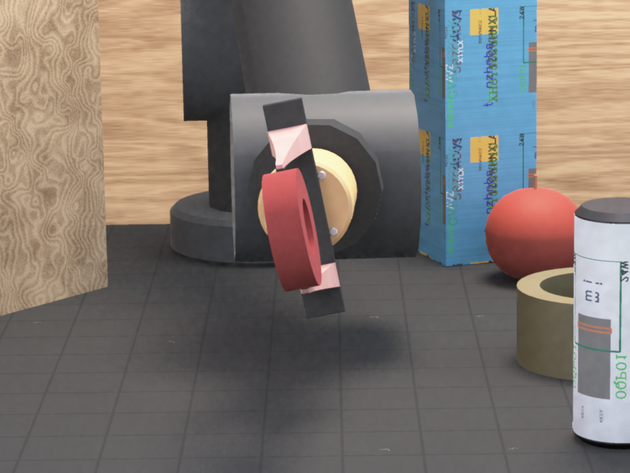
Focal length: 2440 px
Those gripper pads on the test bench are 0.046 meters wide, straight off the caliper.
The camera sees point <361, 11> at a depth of 2.21 meters.
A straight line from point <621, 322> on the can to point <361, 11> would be 0.92 meters long.
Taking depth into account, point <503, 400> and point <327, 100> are 0.23 meters apart.
